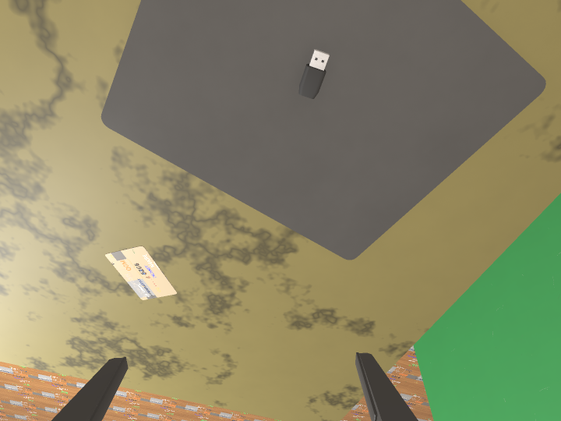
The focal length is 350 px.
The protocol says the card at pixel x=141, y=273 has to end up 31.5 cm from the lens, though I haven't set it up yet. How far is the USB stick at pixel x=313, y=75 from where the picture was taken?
About 27.2 cm from the camera.
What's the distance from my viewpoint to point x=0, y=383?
202.5 cm, roughly.
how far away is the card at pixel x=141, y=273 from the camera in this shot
Somewhere near 43.2 cm.
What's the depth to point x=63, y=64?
Close to 28.9 cm.
